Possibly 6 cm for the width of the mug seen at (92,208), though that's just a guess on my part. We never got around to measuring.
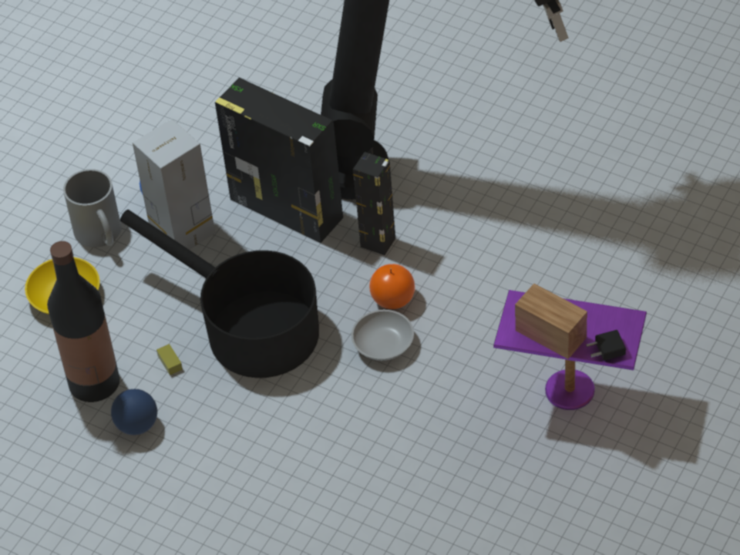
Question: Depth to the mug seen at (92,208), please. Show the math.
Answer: Real span ≈ 7.2 cm
Opposite edges: (69, 213), (115, 203)
Span in the image = √((115 − 69)² + (213 − 203)²) = 47 px
Focal length ≈ 2310 px
Distance from the camera = focal length × real span ÷ span in the image = 2310 × 7.2 ÷ 47 = 353.9 cm
